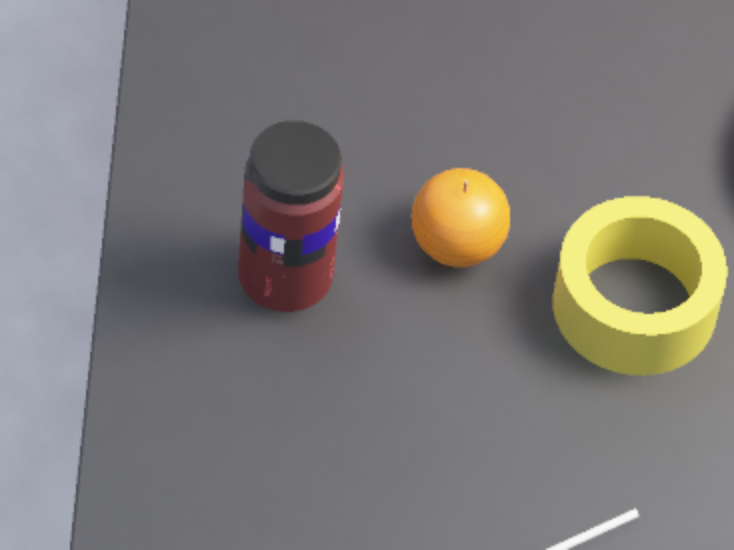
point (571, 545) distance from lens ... 8 feet
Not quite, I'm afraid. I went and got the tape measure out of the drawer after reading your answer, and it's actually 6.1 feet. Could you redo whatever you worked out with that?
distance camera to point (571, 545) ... 6.1 feet
